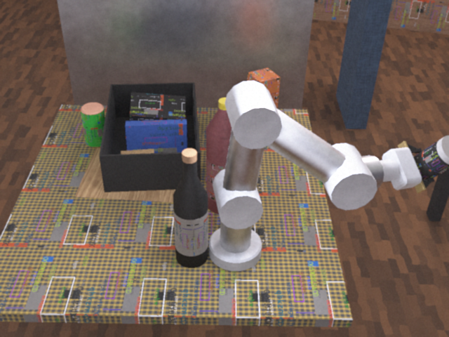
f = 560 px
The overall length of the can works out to 132 mm.
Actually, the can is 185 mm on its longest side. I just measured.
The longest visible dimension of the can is 185 mm.
